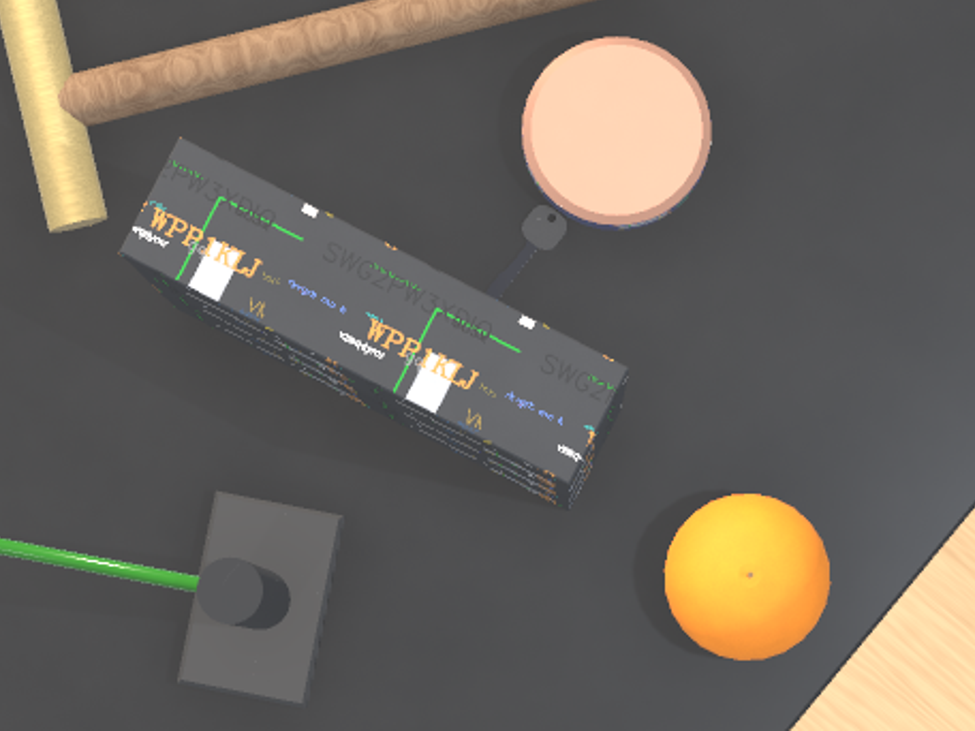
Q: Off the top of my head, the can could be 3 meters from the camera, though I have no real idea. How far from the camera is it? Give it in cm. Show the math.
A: Actual span ≈ 8.4 cm
Opposite edges: (522, 133), (710, 133)
Apparent span = 710 − 522 = 188 px
Focal length ≈ 5110 px
Depth = focal length × actual span ÷ apparent span = 5110 × 8.4 ÷ 188 = 228.3 cm
